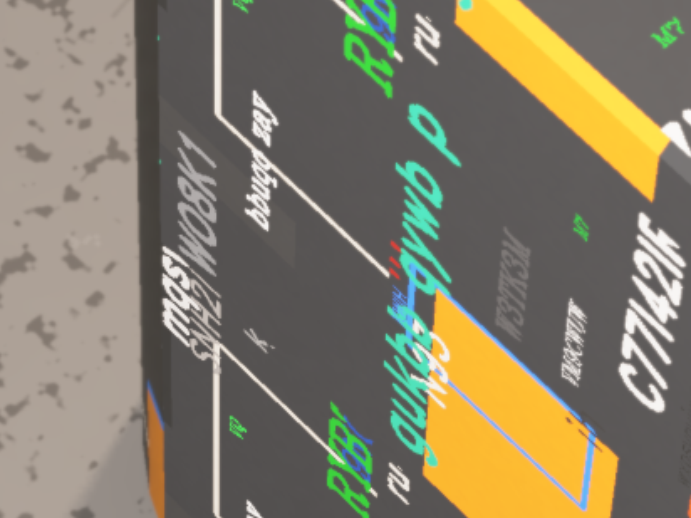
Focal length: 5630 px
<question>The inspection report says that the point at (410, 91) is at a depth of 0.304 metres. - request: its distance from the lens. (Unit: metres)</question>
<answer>0.304m</answer>
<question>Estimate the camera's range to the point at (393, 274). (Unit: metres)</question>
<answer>0.322m</answer>
